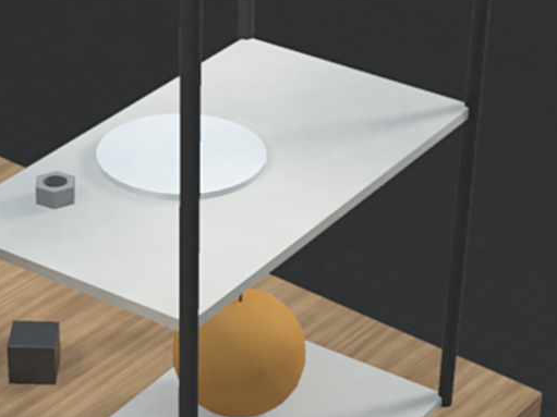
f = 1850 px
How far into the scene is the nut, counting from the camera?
roughly 92.1 cm
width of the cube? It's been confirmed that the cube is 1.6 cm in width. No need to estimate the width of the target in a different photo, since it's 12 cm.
1.6 cm
